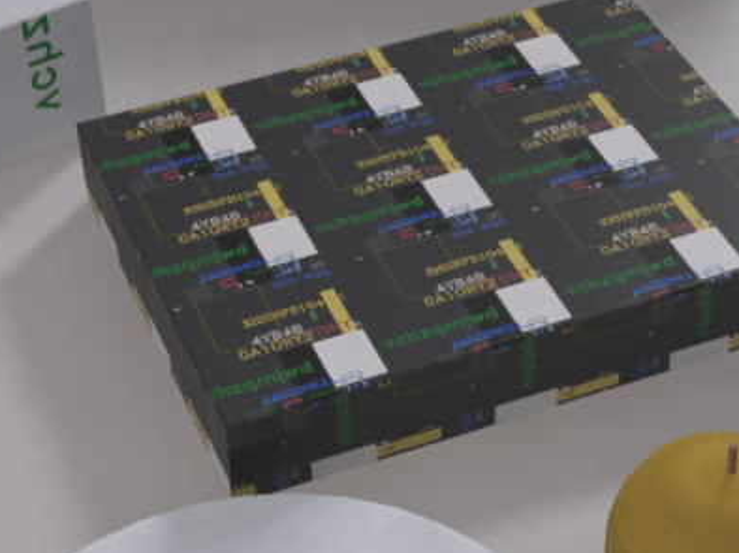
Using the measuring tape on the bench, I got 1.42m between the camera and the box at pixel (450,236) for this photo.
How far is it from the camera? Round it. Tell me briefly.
Depth: 1.42m.

